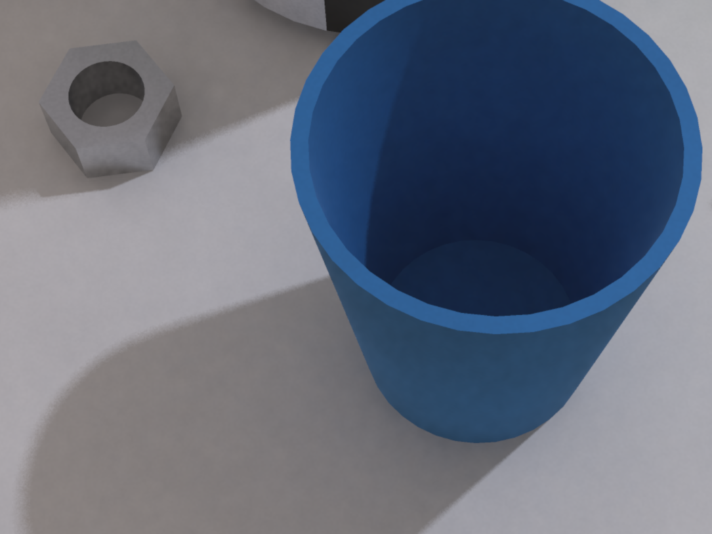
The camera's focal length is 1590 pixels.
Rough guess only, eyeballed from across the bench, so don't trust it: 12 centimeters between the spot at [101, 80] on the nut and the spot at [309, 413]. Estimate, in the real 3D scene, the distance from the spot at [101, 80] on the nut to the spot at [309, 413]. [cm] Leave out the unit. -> 9.1
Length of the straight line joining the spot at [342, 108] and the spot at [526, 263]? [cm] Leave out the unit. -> 7.6
